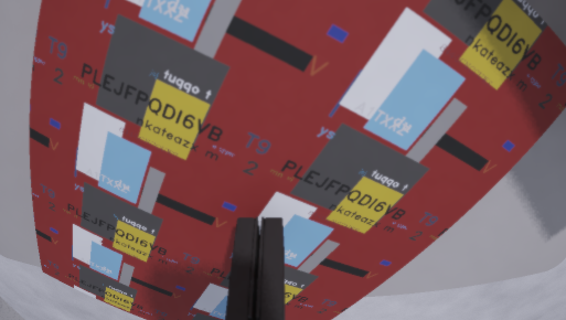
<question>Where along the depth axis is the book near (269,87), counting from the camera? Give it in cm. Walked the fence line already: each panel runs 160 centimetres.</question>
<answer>Roughly 8.9 centimeters.</answer>
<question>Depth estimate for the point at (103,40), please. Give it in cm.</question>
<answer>Roughly 8.2 centimeters.</answer>
